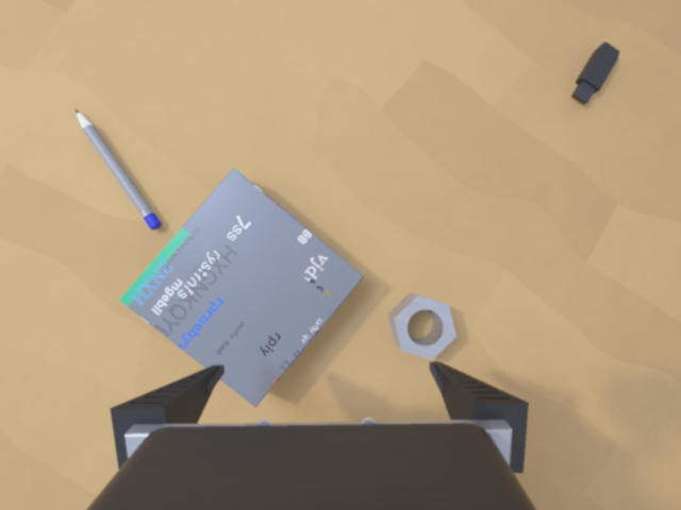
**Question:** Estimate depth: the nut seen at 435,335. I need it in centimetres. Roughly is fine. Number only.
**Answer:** 24

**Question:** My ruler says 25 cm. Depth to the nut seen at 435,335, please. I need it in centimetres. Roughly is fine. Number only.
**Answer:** 25

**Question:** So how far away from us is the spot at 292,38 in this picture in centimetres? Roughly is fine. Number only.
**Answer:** 25

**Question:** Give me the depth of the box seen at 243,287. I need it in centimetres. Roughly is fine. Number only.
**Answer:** 22

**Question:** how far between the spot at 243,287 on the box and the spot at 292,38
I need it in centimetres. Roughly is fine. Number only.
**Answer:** 19

